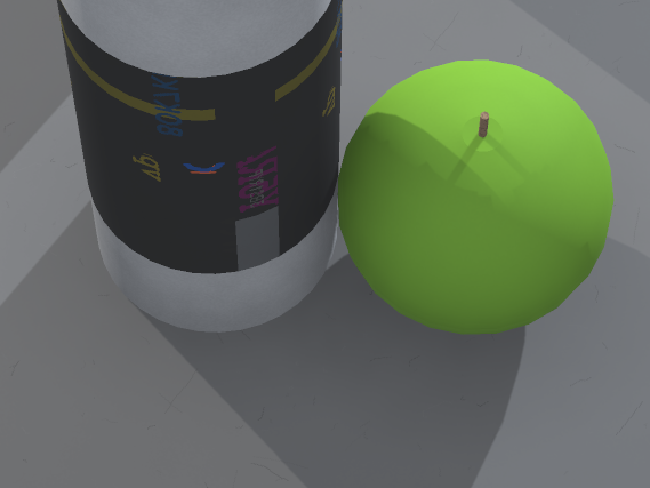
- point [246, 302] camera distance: 743 mm
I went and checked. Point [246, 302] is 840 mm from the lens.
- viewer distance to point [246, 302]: 840 mm
